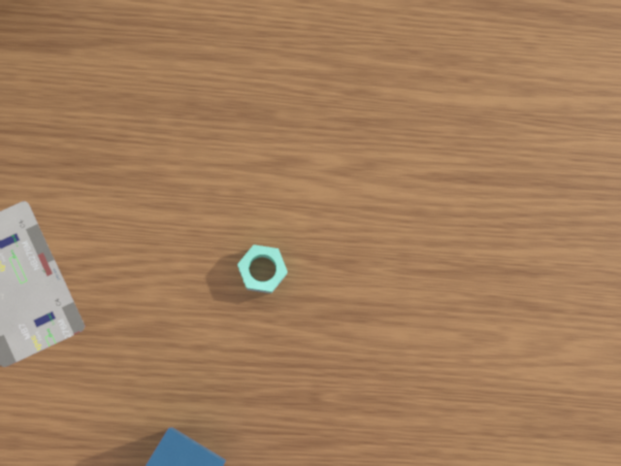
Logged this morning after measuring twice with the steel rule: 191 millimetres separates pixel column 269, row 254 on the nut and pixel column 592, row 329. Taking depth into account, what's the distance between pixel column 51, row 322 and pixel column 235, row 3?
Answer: 214 millimetres
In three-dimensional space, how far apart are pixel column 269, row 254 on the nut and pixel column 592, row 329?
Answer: 191 millimetres
